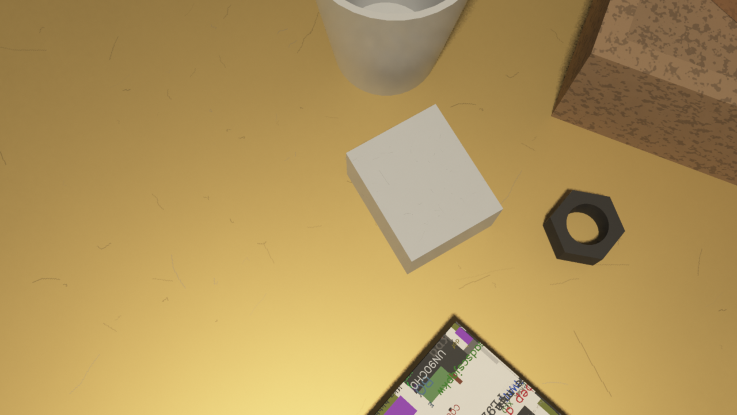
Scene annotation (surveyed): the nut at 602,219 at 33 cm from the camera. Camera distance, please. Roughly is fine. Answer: 33 cm.
